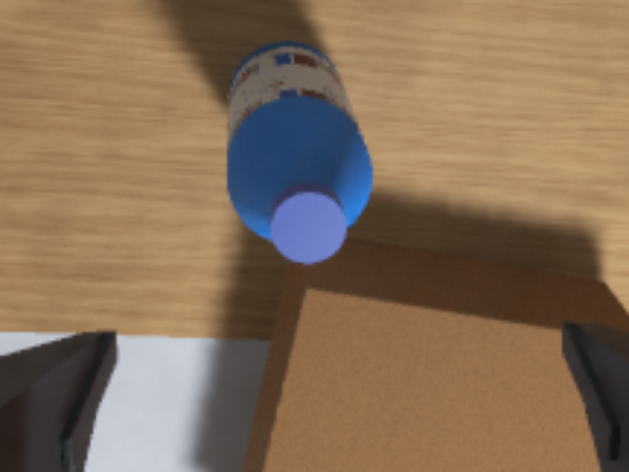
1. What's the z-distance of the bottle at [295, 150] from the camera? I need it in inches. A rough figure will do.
about 18 inches
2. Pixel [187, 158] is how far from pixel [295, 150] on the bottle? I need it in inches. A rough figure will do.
about 7 inches
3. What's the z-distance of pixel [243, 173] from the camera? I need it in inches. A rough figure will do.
about 18 inches
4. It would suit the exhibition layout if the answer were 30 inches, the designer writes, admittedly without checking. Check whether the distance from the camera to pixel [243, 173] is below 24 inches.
yes
